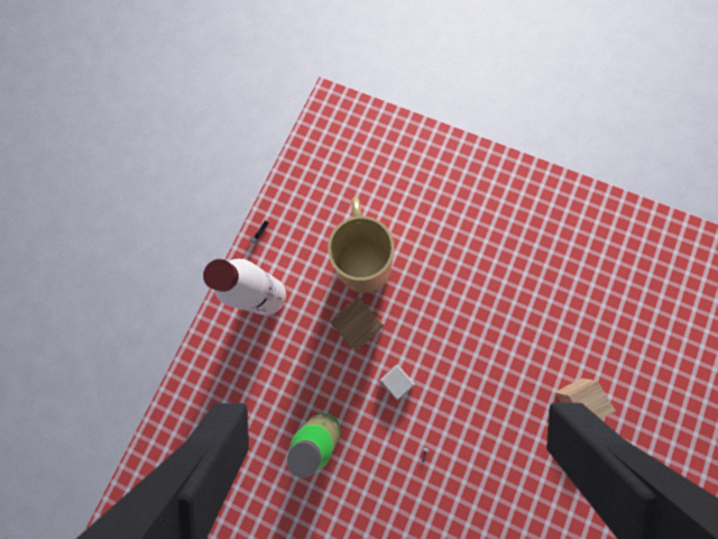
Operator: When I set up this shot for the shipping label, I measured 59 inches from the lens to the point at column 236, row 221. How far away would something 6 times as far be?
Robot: That comes to 354 inches.
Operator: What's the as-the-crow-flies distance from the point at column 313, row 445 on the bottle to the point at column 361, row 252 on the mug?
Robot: 10 inches
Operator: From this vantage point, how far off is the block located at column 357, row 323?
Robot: 18 inches.
